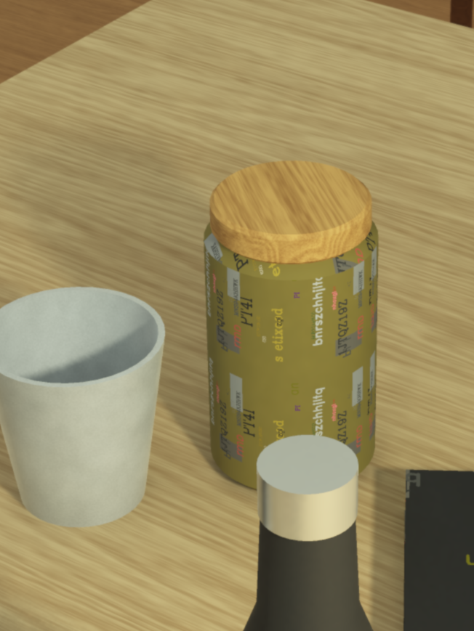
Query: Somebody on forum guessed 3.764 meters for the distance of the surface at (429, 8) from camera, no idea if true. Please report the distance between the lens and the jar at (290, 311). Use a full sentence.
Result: The distance between the lens and the jar at (290, 311) is 0.947 meters.
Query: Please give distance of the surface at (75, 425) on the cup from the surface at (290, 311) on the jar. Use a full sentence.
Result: The direct distance between the surface at (75, 425) on the cup and the surface at (290, 311) on the jar works out to 0.107 meters.
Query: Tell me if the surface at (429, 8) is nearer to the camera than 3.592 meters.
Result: yes
